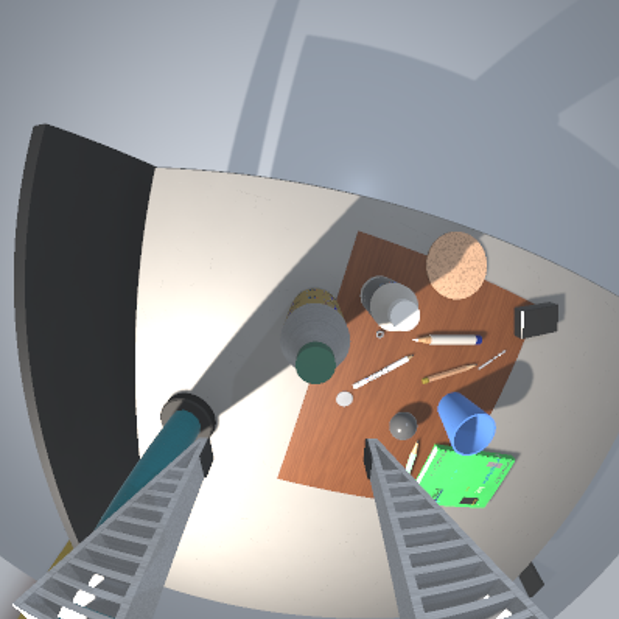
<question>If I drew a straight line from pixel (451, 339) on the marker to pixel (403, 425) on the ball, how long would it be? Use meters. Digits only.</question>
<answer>0.14</answer>
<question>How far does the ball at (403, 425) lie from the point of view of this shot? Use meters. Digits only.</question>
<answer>0.425</answer>
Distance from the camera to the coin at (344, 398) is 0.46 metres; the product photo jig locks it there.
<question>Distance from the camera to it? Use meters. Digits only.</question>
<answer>0.46</answer>
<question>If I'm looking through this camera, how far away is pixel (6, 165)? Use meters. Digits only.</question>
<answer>1.164</answer>
